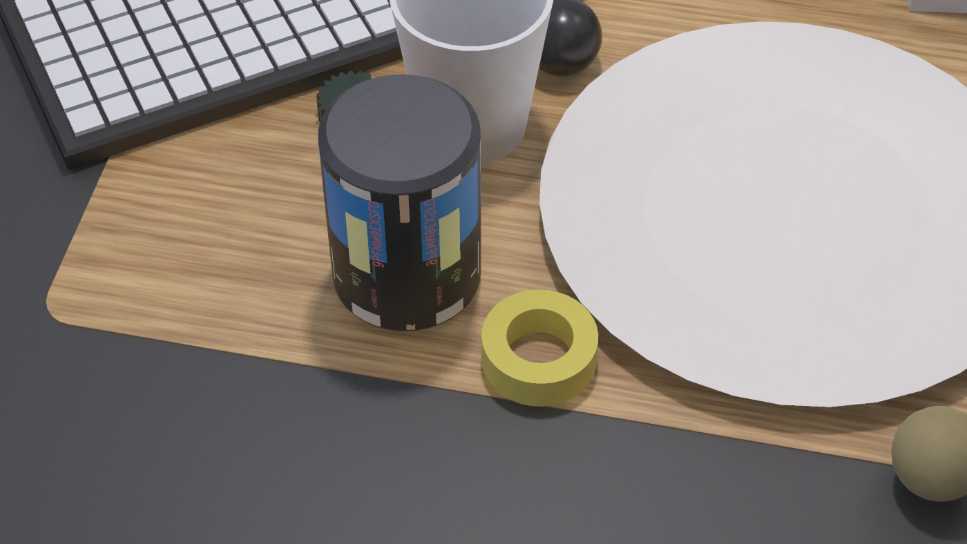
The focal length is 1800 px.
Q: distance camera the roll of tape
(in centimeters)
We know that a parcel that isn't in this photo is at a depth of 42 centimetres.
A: 84.3 centimetres
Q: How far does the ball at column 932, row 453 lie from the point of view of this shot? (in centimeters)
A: 79.4 centimetres
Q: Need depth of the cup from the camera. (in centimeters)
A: 88.1 centimetres
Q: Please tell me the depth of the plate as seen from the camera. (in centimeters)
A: 92.5 centimetres
